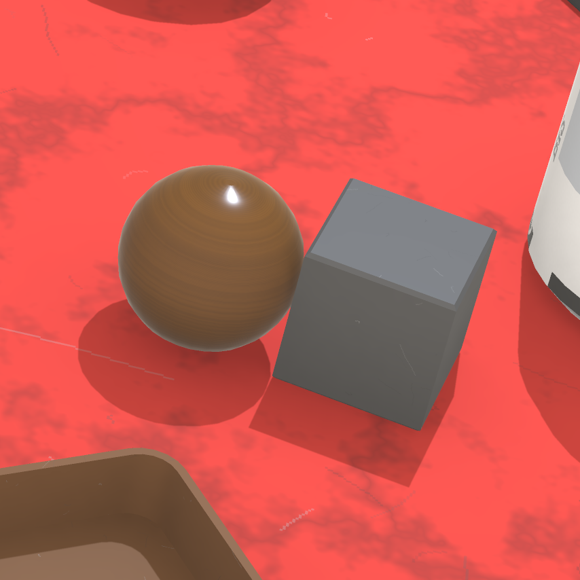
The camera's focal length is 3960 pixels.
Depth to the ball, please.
Approx. 1.039 m.

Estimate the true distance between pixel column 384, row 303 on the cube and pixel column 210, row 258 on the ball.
Approx. 0.048 m.

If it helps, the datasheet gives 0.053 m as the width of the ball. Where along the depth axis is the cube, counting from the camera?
Approx. 1.141 m.

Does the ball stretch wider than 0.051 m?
Yes.

